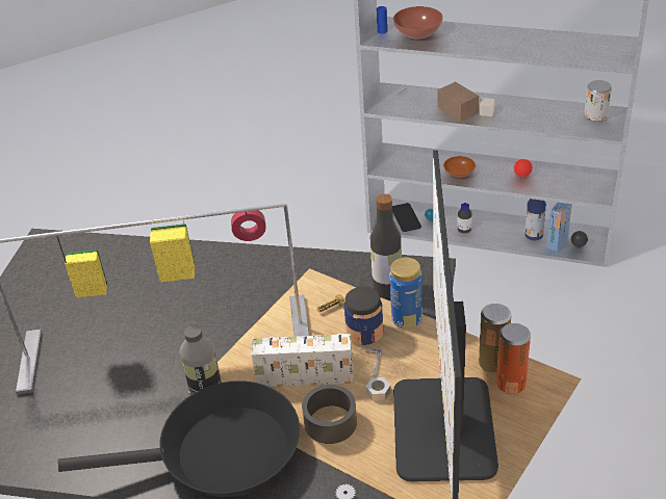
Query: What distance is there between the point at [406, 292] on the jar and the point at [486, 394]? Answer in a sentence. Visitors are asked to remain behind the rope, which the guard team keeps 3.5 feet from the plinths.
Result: The Euclidean distance from the point at [406, 292] on the jar to the point at [486, 394] measures 0.8 feet.
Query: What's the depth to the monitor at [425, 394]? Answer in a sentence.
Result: The camera is separated from the monitor at [425, 394] by 5.7 feet.
